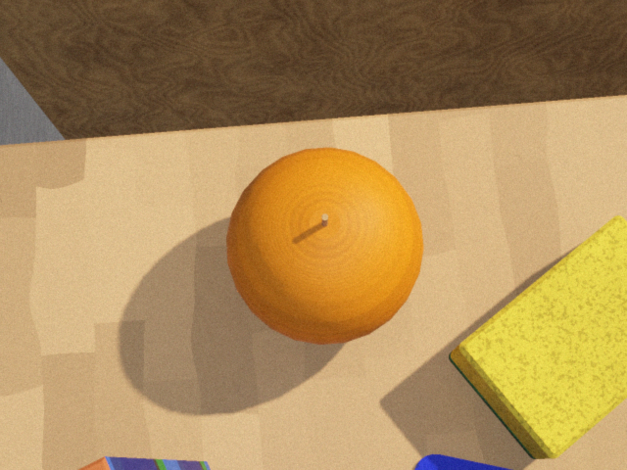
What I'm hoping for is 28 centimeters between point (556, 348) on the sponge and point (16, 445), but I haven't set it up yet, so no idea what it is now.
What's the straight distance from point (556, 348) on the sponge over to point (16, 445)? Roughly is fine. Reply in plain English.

Estimated: 24 centimeters.

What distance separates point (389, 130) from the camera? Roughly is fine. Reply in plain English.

Estimated at 46 centimeters.

